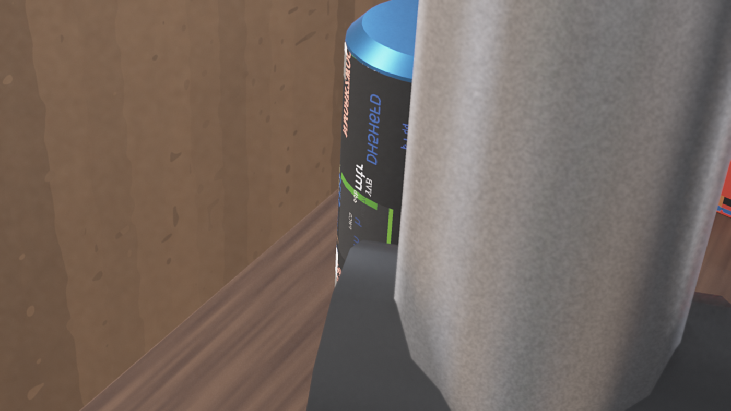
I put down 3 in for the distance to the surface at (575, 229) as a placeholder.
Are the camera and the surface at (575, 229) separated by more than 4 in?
Yes.
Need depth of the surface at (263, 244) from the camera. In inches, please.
41 in.
